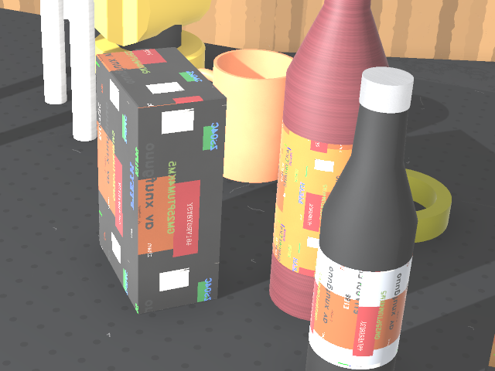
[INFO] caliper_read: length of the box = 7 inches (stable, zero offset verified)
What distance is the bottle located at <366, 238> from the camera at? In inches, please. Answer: 19.8 inches.
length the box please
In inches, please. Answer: 7 inches.
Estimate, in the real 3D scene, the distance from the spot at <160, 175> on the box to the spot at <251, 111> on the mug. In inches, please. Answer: 8.1 inches.
